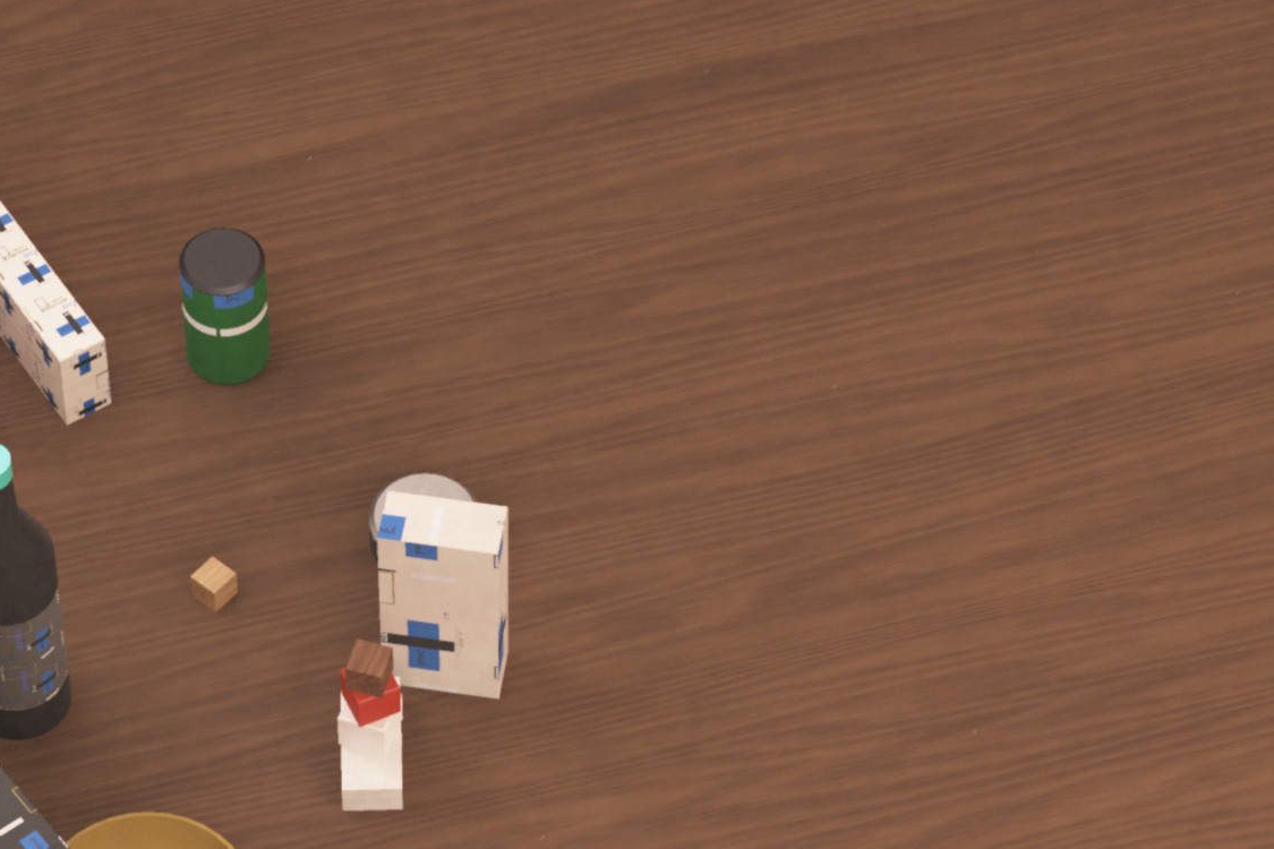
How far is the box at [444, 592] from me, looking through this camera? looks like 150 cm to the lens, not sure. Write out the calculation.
Real size ≈ 9.6 cm
Edge pixels: (380, 595), (507, 594)
Size in the image = √((507 − 380)² + (595 − 594)²) = 127 px
Focal length ≈ 5340 px
Depth = focal length × real size / size in the image = 5340 × 9.6 / 127 = 403.7 cm
